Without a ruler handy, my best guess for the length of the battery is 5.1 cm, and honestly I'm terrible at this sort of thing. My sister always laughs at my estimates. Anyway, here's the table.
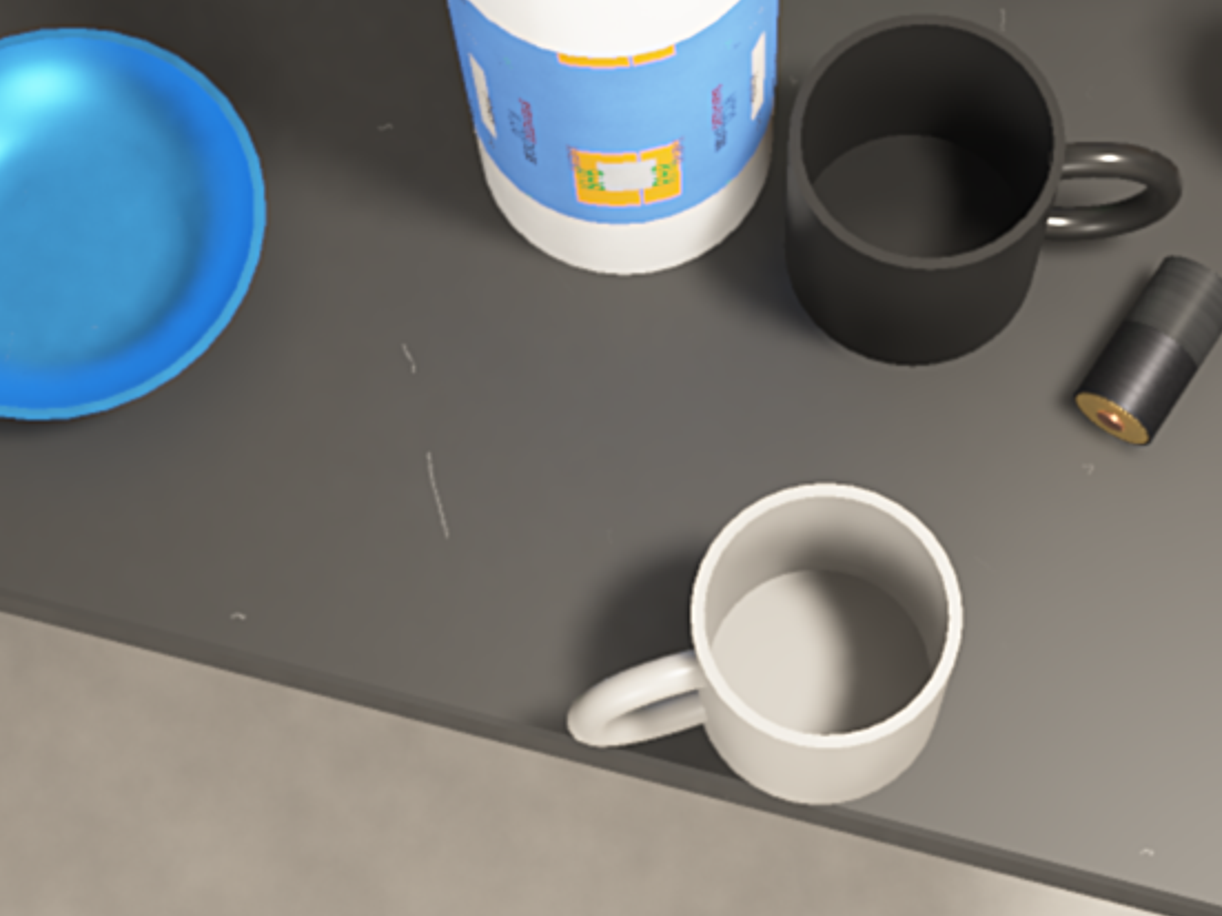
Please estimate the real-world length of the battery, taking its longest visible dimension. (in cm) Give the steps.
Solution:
Depth ≈ 84.7 cm
Endpoints: (1104, 430), (1210, 268)
Span in the image = √((1210 - 1104)² + (430 - 268)²) = 194 px
Focal length ≈ 2970 px
Physical span = depth × span in the image / focal length = 84.7 × 194 / 2970 = 5.5 cm
